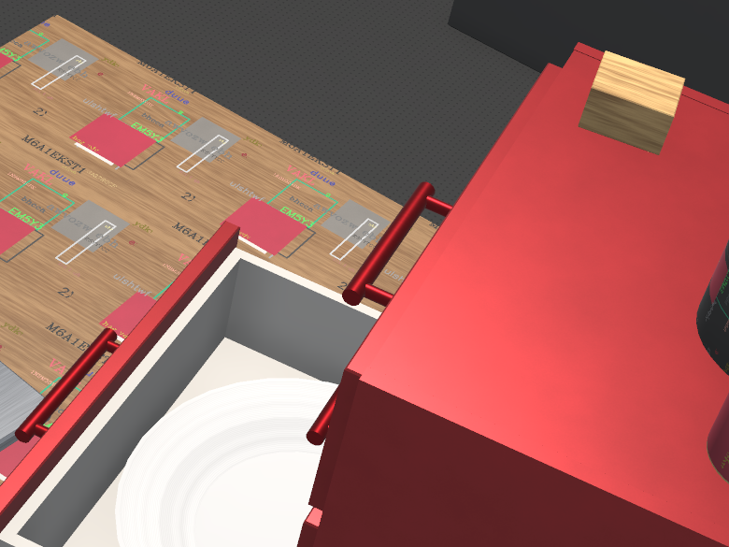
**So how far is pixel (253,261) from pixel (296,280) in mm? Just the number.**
34

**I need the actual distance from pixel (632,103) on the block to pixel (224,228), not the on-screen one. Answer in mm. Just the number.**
365

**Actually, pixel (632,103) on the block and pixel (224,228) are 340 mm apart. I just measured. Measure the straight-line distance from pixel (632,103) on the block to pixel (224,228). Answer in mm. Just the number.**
340

